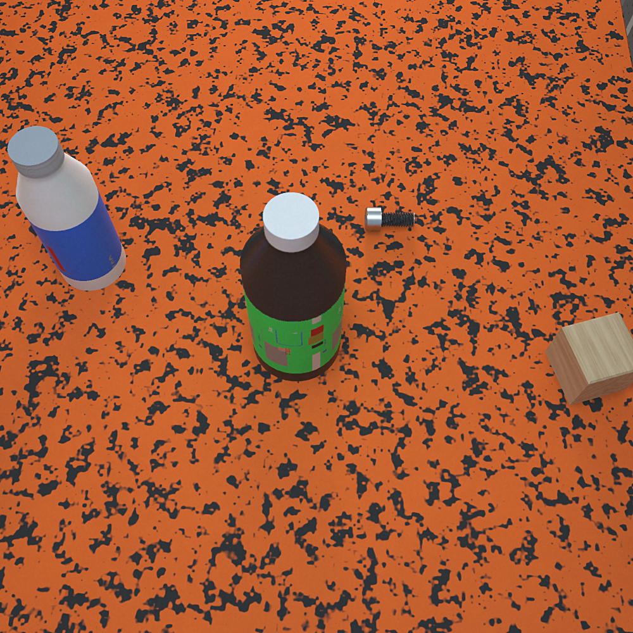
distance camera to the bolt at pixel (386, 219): 22 inches
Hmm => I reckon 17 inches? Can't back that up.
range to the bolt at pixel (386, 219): 22 inches
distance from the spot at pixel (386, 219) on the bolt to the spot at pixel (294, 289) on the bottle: 7 inches
